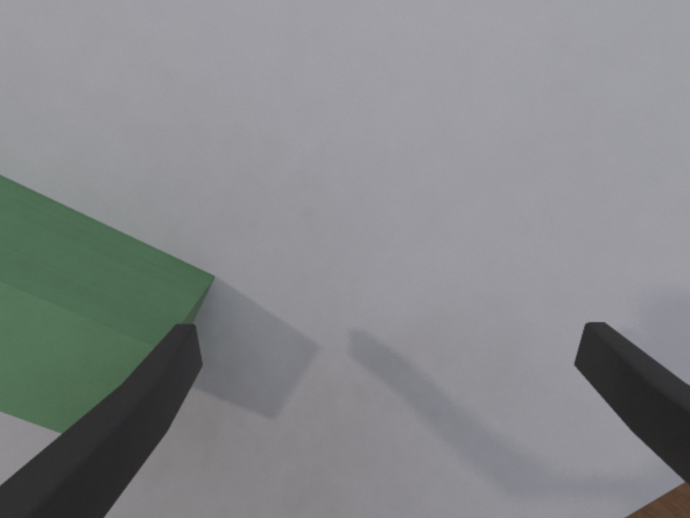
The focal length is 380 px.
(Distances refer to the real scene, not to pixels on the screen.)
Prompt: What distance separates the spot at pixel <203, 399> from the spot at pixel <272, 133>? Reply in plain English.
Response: approx 11.1 cm

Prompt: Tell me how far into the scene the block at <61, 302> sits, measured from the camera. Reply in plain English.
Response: Estimated at 9 cm.

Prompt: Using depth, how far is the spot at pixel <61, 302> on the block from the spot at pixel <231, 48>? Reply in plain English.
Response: It's about 8.1 cm.

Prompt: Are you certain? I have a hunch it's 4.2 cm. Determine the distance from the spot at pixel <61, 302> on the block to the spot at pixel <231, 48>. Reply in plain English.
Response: Somewhere around 8.1 cm.

